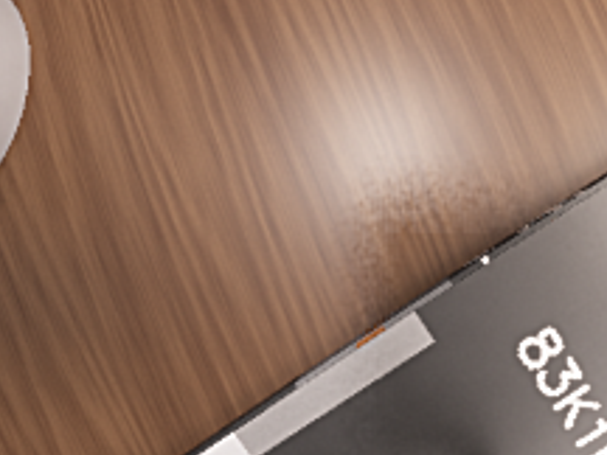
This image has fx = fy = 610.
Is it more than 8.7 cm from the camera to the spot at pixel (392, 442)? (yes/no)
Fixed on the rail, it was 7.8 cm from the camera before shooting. no
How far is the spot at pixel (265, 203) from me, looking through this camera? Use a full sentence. Measured from the camera, the spot at pixel (265, 203) is 8.9 cm away.
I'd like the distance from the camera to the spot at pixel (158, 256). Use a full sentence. Along the camera's viewing axis, the spot at pixel (158, 256) is 9.2 cm out.
